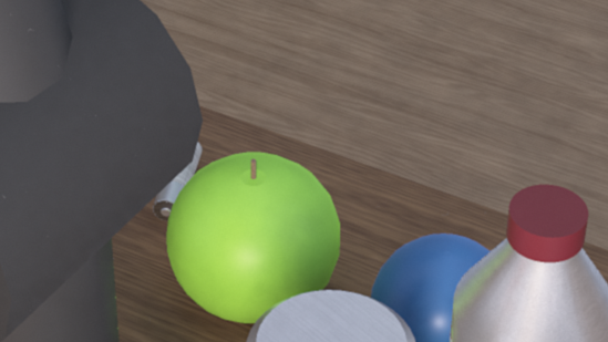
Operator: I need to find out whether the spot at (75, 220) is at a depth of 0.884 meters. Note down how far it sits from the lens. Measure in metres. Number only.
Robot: 0.669
